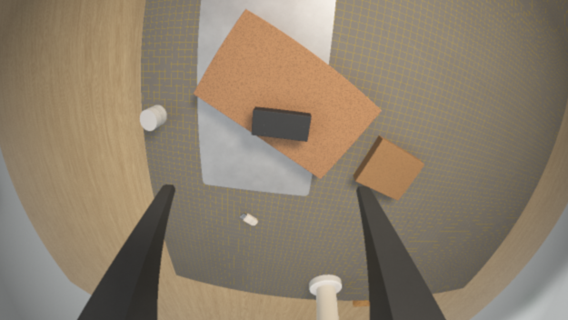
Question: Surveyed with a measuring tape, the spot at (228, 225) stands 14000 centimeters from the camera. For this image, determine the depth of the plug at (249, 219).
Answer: approximately 44.7 centimeters

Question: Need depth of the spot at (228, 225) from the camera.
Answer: I think there's been a mix-up: it looks like 46.9 centimeters, not 14000 centimeters.

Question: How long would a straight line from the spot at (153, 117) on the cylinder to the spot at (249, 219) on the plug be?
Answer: approximately 27.4 centimeters

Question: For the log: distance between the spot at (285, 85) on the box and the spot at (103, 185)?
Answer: approximately 189.4 centimeters

